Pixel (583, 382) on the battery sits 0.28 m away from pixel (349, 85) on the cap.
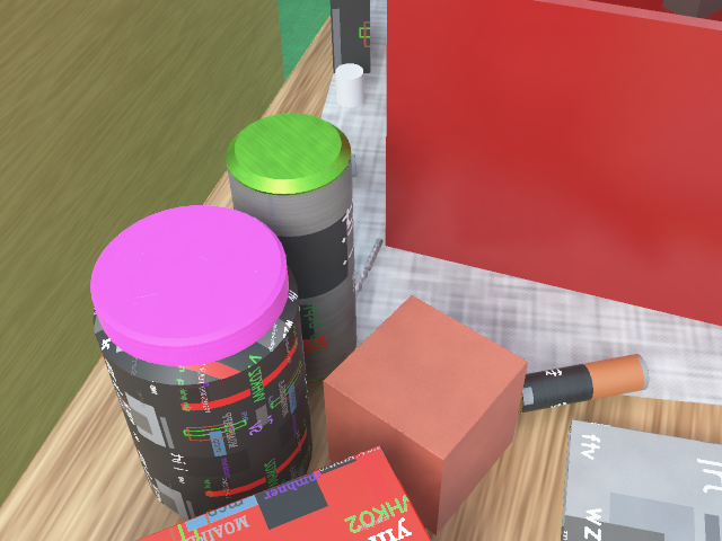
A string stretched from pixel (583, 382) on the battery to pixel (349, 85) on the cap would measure 0.28 m.
